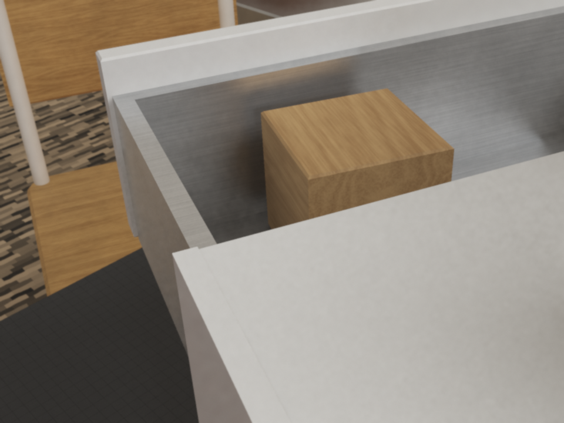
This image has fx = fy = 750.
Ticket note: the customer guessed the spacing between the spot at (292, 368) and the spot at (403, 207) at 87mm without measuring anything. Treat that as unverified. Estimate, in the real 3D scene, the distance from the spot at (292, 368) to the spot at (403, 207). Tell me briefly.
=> Straight-line distance, the spot at (292, 368) to the spot at (403, 207): 62mm.
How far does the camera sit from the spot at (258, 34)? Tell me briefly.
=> The depth of the spot at (258, 34) is 328mm.
